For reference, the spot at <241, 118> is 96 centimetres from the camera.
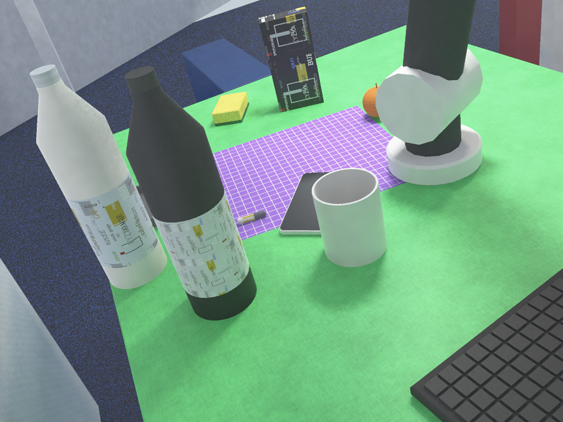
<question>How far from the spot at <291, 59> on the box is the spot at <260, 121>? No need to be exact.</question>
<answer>12 centimetres</answer>
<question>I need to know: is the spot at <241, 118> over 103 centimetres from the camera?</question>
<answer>no</answer>
